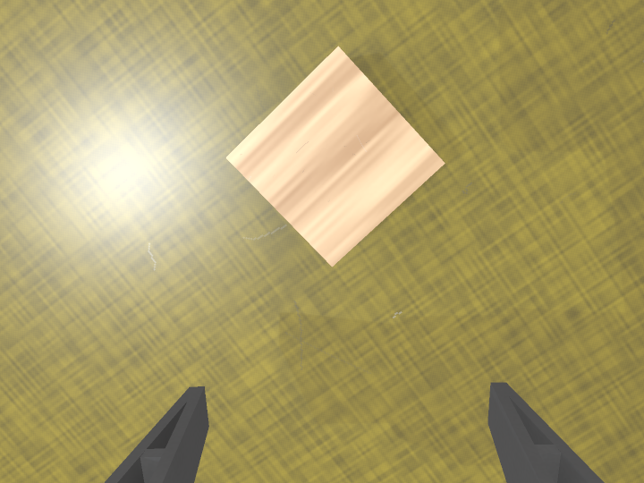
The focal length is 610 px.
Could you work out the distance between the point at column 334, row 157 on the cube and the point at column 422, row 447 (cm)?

10.9

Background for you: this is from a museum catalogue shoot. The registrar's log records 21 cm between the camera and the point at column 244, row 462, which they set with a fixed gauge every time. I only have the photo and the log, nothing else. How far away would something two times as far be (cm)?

42

